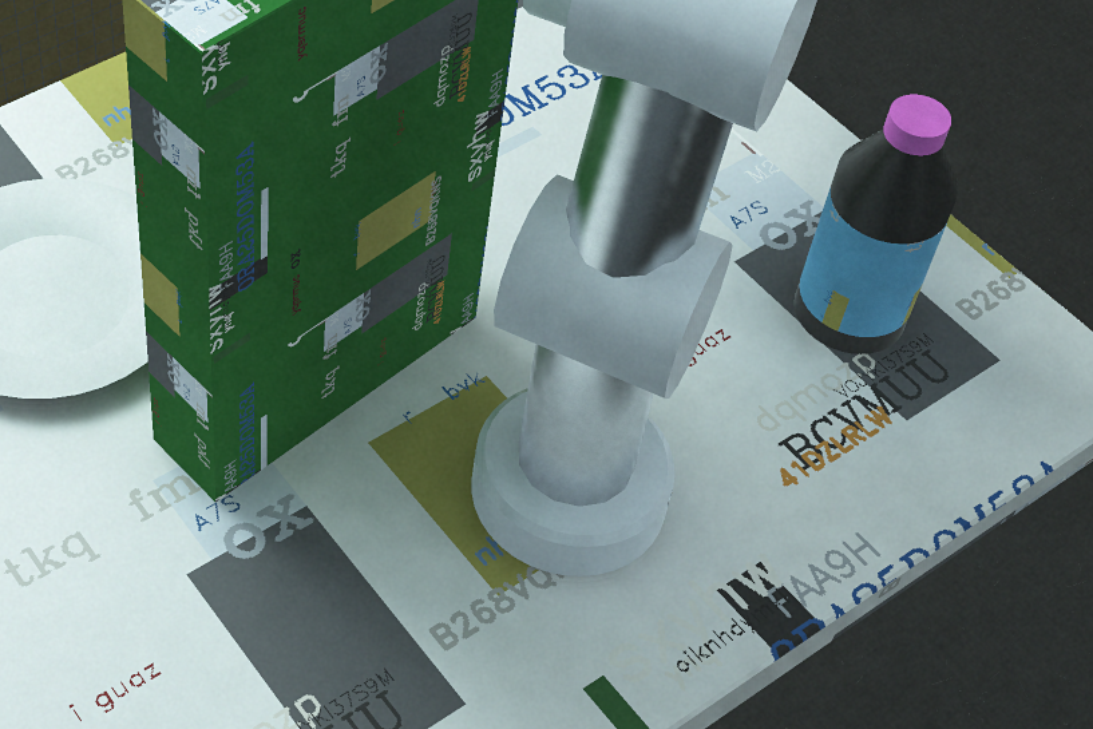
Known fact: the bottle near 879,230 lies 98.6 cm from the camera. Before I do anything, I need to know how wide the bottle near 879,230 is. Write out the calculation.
Distance from the camera = 98.6 cm (as stated)
Edges: (824, 204), (938, 242)
Size in the image = √((938 - 824)² + (242 - 204)²) = 120 px
Focal length ≈ 1920 px
Actual size = distance from the camera × size in the image / focal length = 98.6 × 120 / 1920 = 6.2 cm
